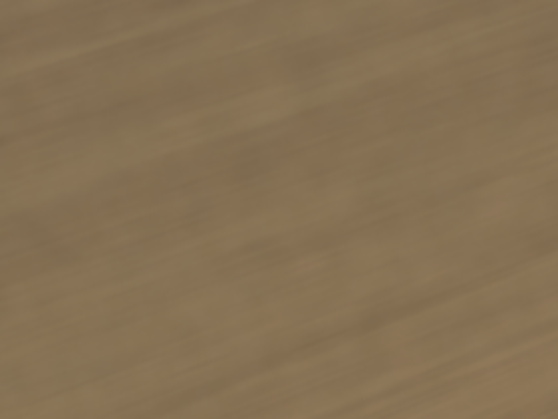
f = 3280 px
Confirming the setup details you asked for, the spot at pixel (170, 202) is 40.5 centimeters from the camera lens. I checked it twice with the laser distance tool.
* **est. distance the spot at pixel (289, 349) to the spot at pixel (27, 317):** 4.4 centimeters
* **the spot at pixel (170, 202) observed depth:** 40.5 centimeters
